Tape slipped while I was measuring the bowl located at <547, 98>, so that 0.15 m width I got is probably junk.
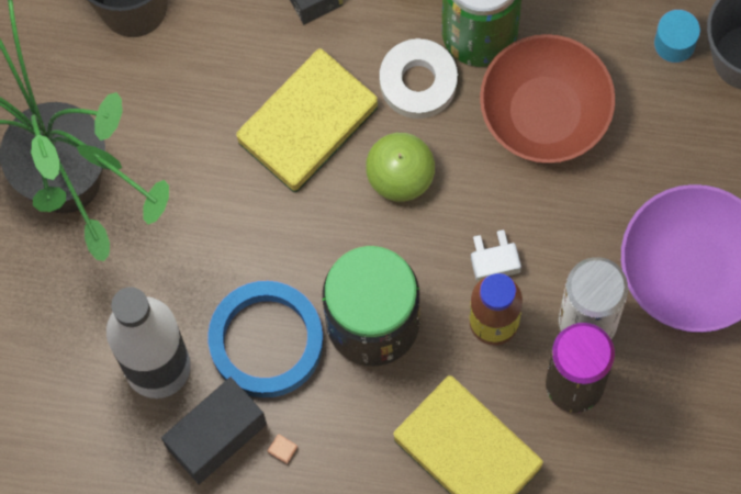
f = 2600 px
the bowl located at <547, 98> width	0.12 m
